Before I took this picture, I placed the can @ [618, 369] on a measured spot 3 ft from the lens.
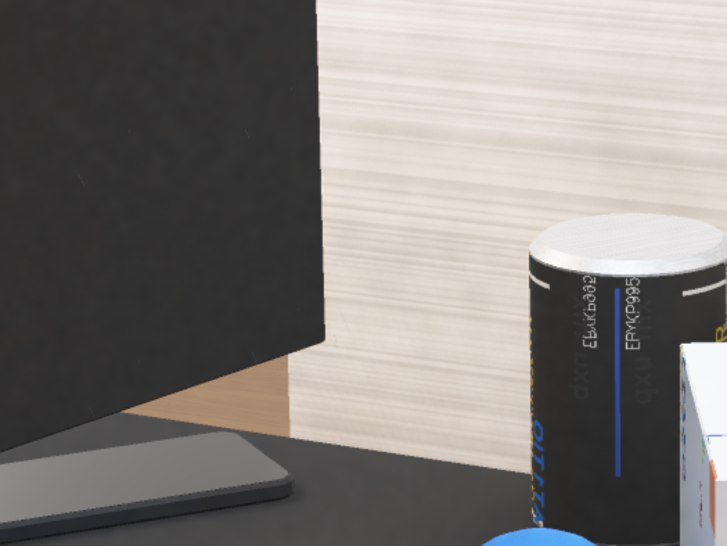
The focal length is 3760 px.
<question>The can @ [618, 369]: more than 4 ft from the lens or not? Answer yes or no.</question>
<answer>No.</answer>
